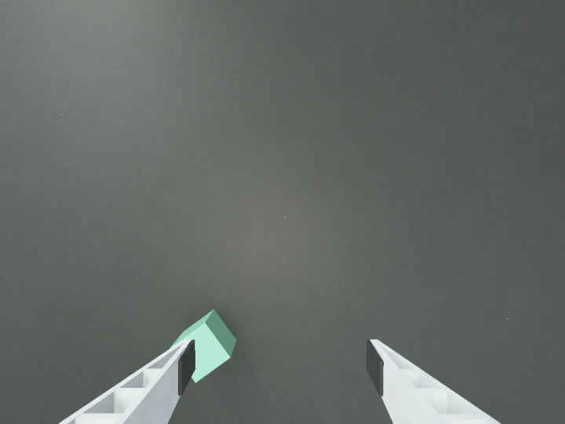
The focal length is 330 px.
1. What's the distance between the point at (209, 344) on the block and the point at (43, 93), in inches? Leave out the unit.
10
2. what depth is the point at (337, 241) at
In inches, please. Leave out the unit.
11.2
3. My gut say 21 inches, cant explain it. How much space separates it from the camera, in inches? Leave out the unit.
11.2
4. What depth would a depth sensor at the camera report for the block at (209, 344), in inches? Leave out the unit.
9.9
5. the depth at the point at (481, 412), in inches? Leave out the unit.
3.2
